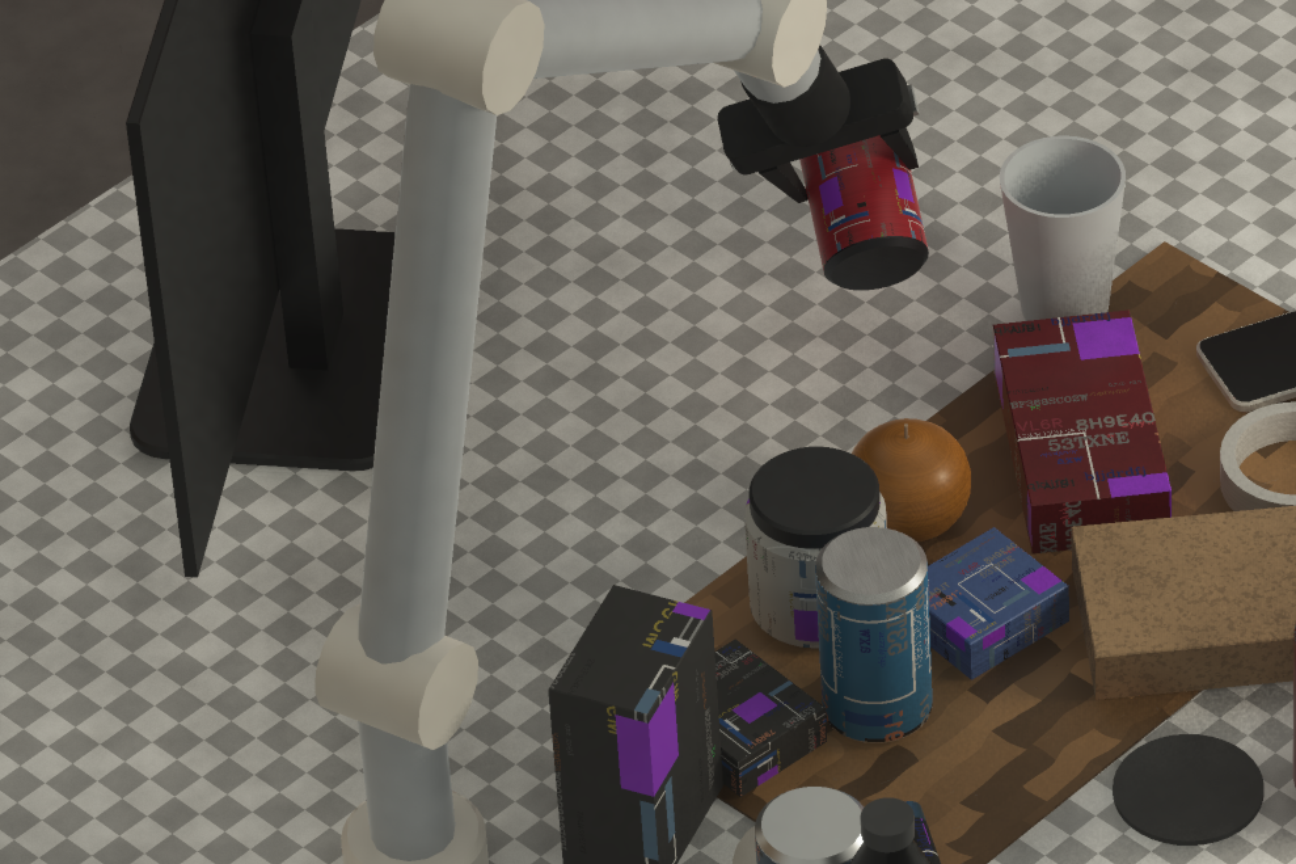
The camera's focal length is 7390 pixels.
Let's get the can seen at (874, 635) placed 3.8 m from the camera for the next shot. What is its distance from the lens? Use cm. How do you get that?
Physical size ~ 13.3 cm
Edges: (869, 527), (879, 742)
Size in the image = sqrt((879 - 869)**2 + (742 - 527)**2) = 215 px
Depth = focal length * physical size / size in the image = 7390 * 13.3 / 215 = 457.1 cm
